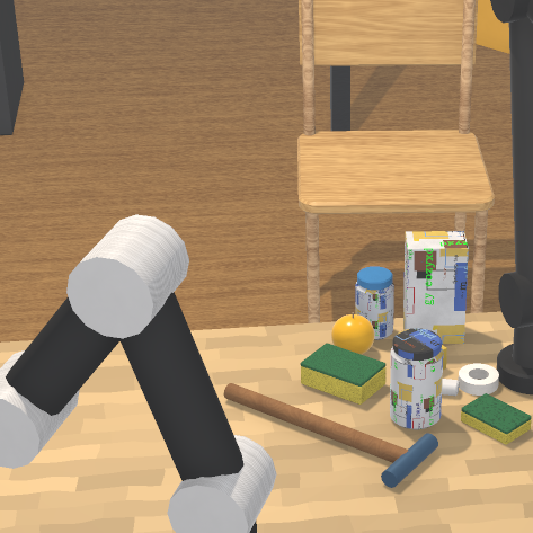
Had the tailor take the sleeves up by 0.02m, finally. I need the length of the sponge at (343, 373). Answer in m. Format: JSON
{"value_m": 0.12}
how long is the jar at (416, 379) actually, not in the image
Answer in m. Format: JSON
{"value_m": 0.15}
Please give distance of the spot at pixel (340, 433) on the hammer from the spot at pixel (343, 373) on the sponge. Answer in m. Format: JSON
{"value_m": 0.13}
